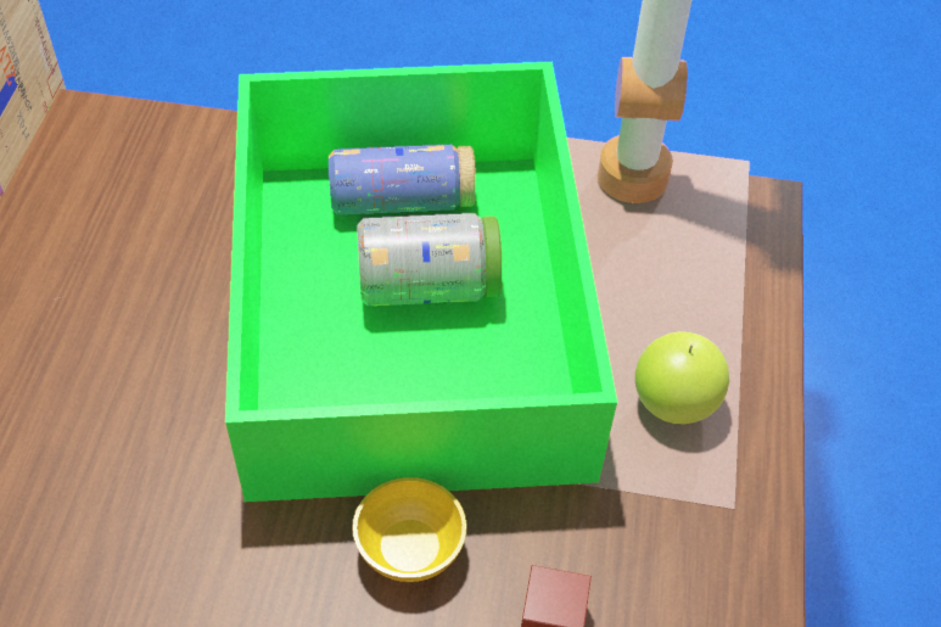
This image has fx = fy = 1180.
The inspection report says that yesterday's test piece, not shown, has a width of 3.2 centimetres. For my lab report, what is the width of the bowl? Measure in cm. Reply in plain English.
It's about 8.7 centimetres across.
